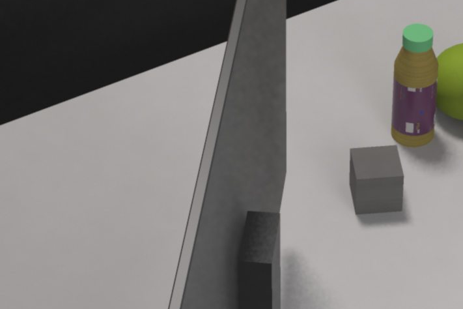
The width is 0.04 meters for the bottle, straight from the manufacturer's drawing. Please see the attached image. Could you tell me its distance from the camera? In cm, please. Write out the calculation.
Physical size = 4.0 cm (from the question)
Edges: (393, 84), (436, 86)
Size in the image = sqrt((436 - 393)**2 + (86 - 84)**2) = 43 px
Focal length ~ 1900 px
Depth = focal length * physical size / size in the image = 1900 * 4.0 / 43 = 176.7 cm
